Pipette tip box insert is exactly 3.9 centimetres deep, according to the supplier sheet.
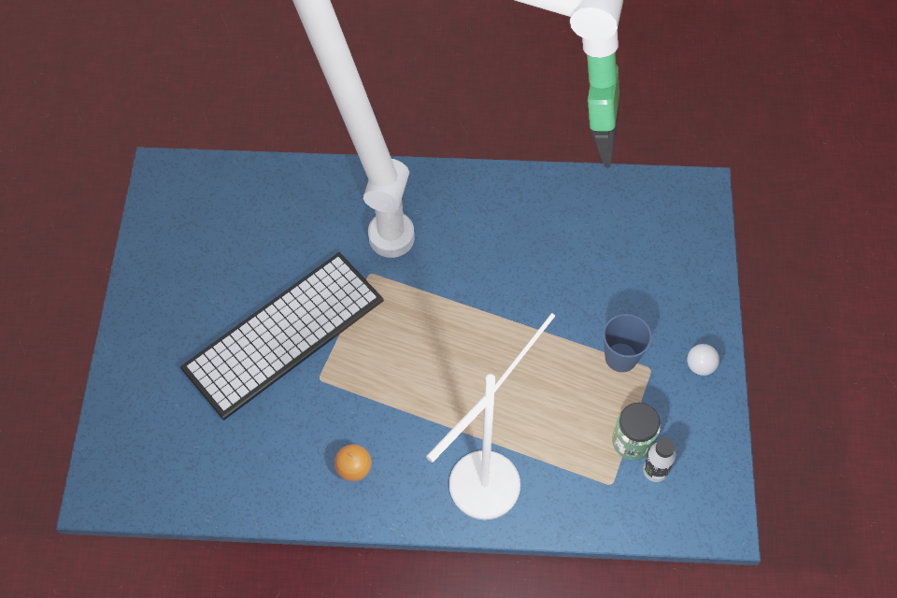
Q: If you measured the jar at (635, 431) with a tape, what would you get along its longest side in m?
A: 0.1 m.
